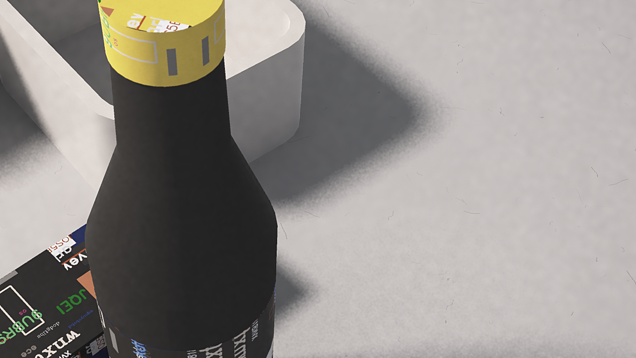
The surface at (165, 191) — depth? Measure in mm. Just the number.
253
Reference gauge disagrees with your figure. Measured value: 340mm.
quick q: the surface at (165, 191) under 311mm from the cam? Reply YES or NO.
NO.
